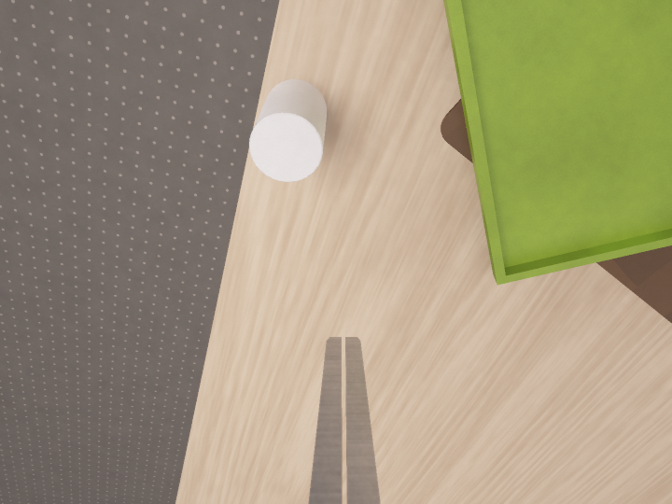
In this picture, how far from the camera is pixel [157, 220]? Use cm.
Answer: 135.6 cm
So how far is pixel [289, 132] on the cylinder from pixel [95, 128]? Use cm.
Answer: 119.1 cm
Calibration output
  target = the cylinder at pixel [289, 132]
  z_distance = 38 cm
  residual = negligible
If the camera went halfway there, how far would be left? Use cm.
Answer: 19 cm
